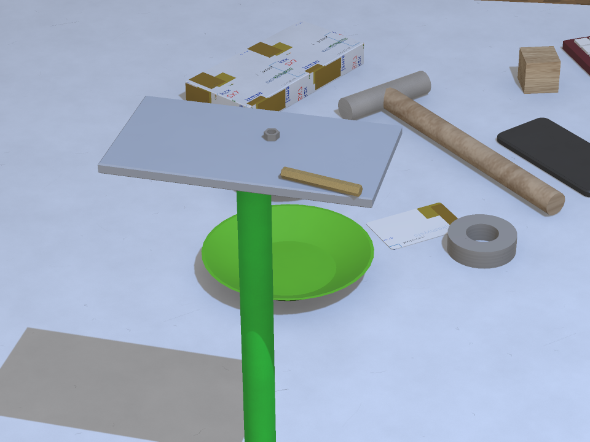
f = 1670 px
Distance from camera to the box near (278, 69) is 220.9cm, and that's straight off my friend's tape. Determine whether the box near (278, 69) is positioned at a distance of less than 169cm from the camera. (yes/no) No
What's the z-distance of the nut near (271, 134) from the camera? Around 137.3cm
